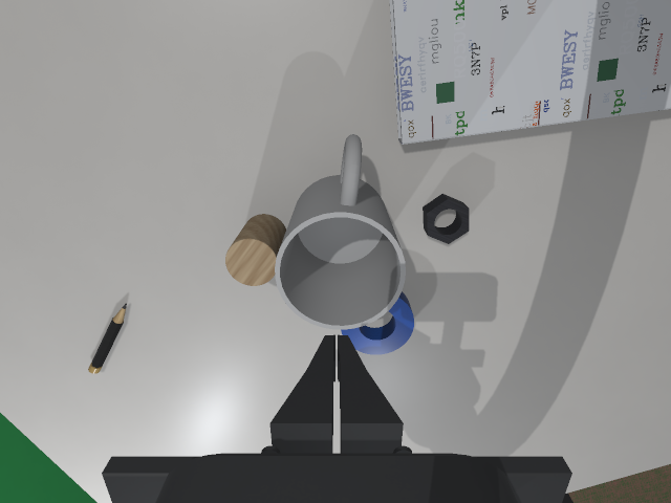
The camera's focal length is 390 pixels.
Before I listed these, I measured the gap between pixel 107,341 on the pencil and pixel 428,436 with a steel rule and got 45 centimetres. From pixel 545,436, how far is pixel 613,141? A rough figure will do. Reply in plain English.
Measured in 3D, the distance from pixel 545,436 to pixel 613,141 is 41 centimetres.
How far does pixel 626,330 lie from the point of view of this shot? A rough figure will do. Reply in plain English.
Relative to the camera, pixel 626,330 sits at a depth of 48 centimetres.
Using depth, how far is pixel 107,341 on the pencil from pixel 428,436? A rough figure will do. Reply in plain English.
Measured point to point, pixel 107,341 on the pencil and pixel 428,436 are 45 centimetres apart.
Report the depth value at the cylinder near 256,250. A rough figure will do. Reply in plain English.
Along the camera's viewing axis, the cylinder near 256,250 is 36 centimetres out.
